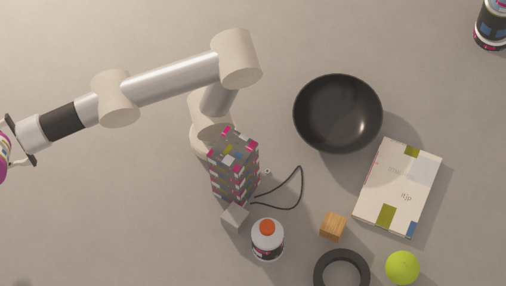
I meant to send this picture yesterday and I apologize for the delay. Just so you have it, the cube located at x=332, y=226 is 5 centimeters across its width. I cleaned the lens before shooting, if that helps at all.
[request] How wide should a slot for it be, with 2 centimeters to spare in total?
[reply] 7 centimeters.
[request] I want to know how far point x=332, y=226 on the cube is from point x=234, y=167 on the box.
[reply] Approximately 30 centimeters.
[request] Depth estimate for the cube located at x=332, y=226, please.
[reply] Approximately 235 centimeters.
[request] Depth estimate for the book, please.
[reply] Approximately 242 centimeters.
